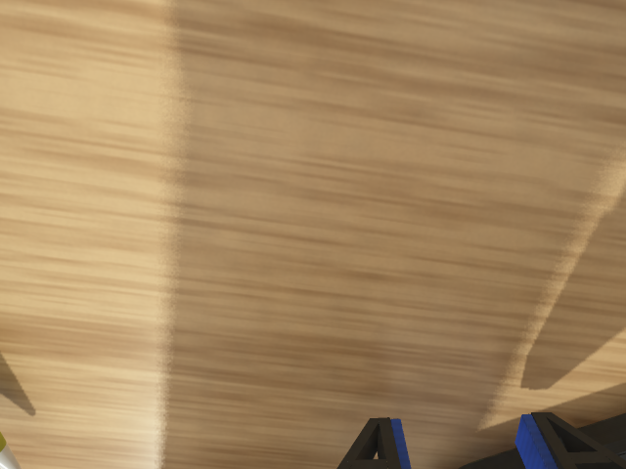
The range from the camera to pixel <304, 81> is 3in.
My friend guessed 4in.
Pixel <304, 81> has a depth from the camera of 3in.
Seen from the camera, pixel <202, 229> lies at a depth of 4in.
